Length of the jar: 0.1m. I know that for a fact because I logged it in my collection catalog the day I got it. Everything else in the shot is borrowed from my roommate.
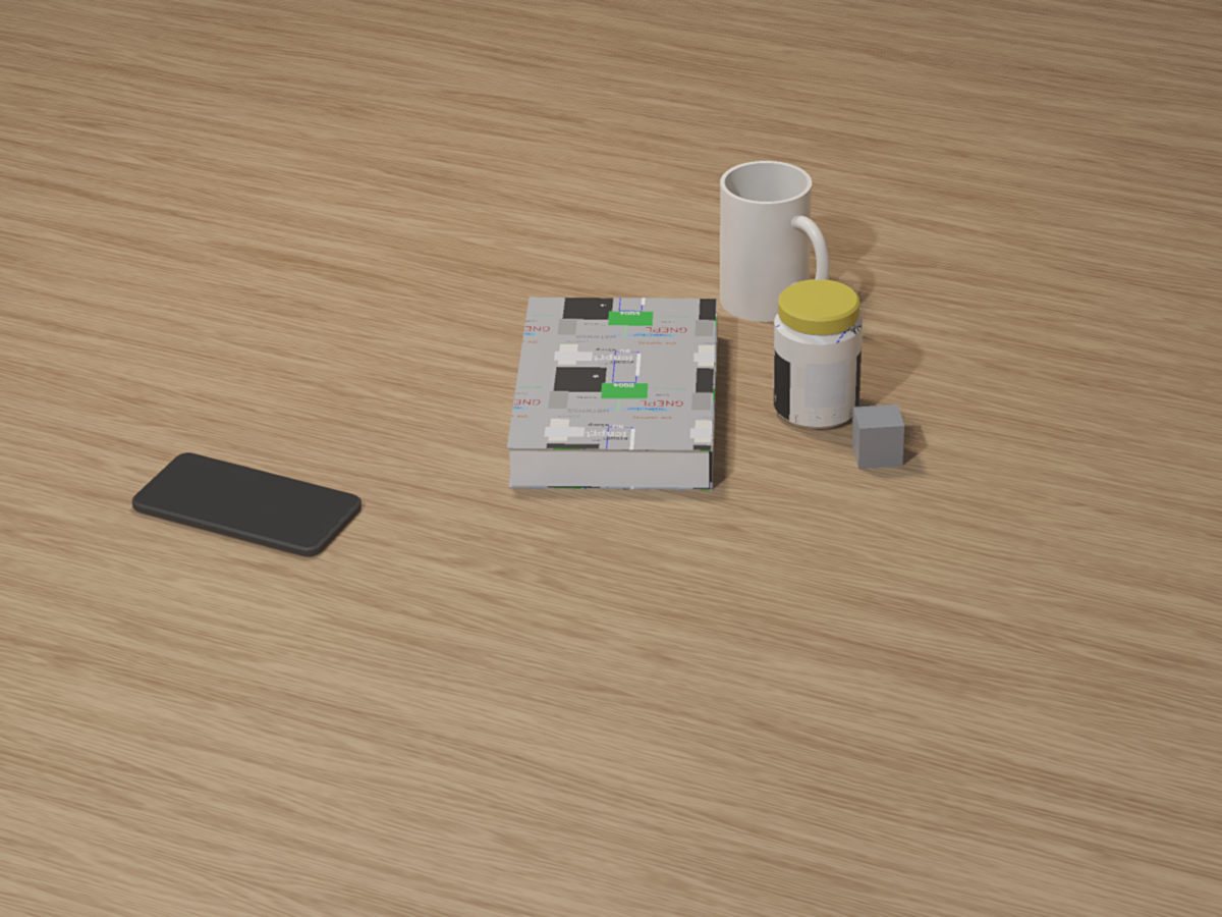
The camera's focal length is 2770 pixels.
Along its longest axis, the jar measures 0.1m.
